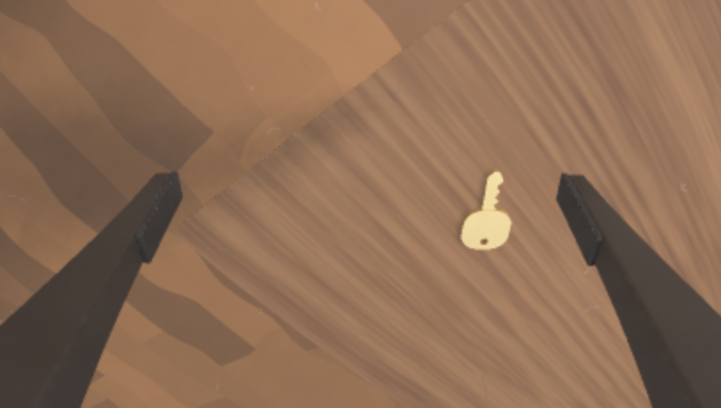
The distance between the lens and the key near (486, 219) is 23.8 centimetres.
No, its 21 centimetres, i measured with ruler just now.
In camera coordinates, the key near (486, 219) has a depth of 21 centimetres.
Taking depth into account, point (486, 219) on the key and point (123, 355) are 21.6 centimetres apart.
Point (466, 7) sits 16.3 centimetres from the camera.
